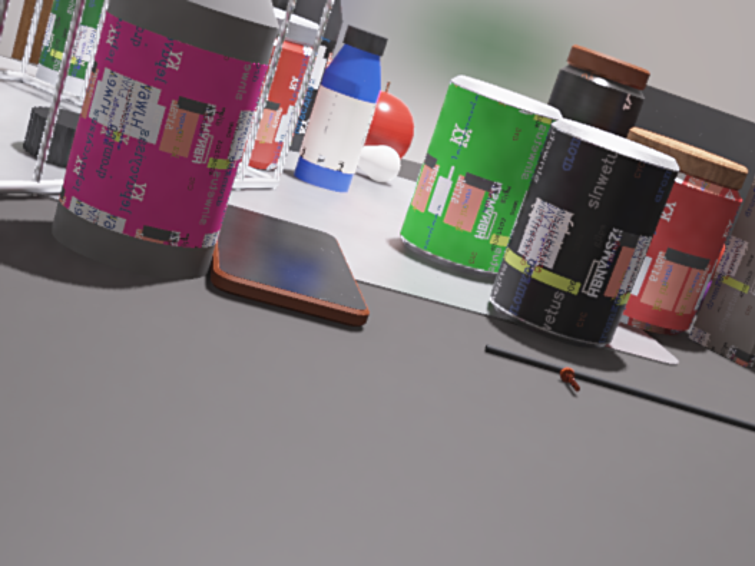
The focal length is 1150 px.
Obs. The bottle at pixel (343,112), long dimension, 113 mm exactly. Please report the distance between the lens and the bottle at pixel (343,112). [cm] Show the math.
Physical size ~ 11.3 cm (your figure)
Endpoints: (319, 187), (367, 32)
Size in pixels = sqrt((367 - 319)**2 + (187 - 32)**2) = 162 px
Distance from the camera = focal length * physical size / size in pixels = 1150 * 11.3 / 162 = 80.2 cm
